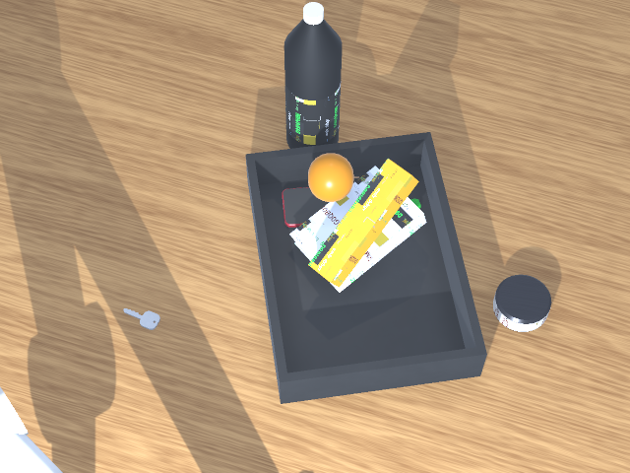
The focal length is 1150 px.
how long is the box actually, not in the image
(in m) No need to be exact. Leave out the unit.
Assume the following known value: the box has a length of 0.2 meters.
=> 0.2
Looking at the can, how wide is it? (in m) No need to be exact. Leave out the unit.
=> 0.1
